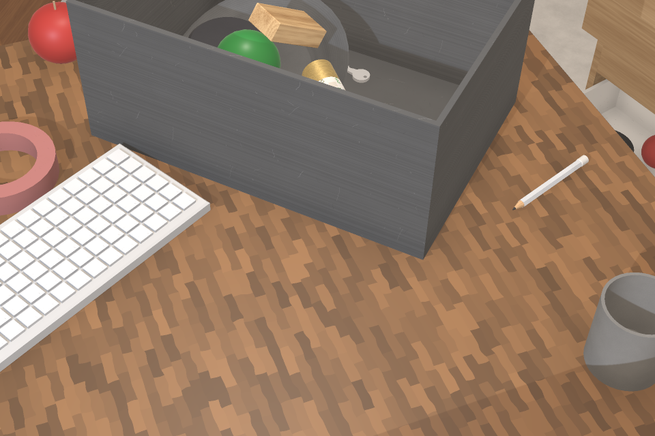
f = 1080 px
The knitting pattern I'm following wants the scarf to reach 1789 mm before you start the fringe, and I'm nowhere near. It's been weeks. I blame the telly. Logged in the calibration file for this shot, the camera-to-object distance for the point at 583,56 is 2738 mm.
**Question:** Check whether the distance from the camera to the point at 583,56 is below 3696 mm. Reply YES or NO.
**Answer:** YES.

